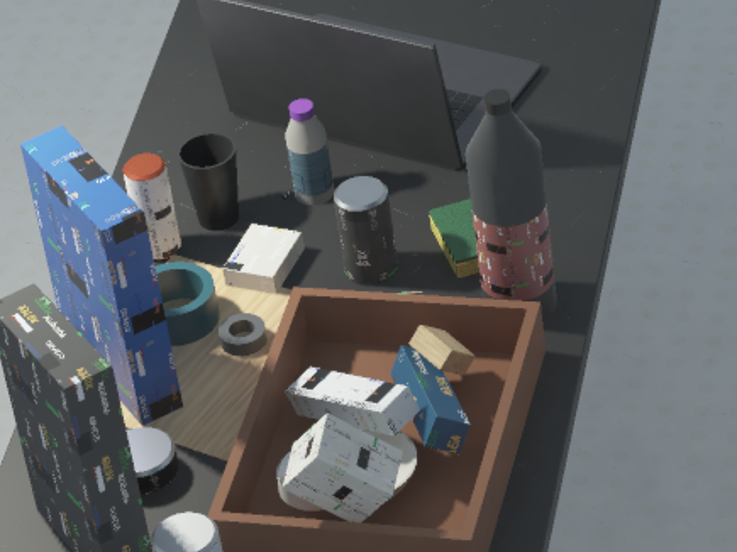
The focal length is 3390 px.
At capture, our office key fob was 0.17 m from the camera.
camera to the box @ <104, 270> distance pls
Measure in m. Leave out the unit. 3.85
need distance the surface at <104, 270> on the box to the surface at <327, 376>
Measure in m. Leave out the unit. 0.29
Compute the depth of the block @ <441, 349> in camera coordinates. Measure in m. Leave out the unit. 3.91
